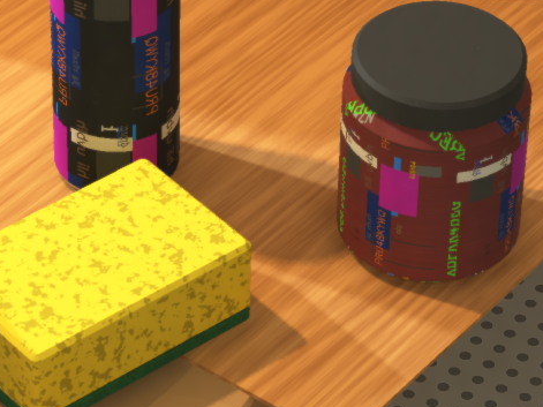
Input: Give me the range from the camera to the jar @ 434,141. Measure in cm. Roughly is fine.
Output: 130 cm from the camera.
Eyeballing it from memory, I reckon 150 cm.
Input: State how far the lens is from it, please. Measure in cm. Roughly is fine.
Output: Somewhere near 130 cm.
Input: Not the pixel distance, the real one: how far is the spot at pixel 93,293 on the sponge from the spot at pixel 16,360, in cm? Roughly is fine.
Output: 4 cm
